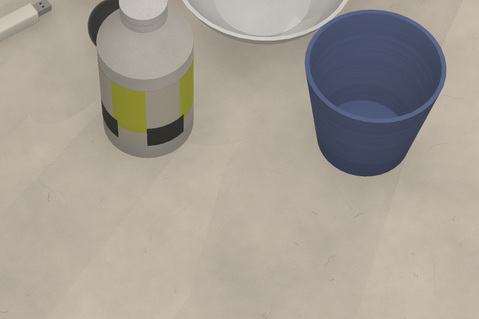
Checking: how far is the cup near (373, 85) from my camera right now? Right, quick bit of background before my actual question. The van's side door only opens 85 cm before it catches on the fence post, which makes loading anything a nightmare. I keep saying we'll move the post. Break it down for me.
Real span ≈ 8.6 cm
Edge pixels: (305, 56), (424, 121)
Span in pixels = √((424 - 305)² + (121 - 56)²) = 136 px
Focal length ≈ 1510 px
Distance from the camera = focal length × real span / span in pixels = 1510 × 8.6 / 136 = 95.5 cm
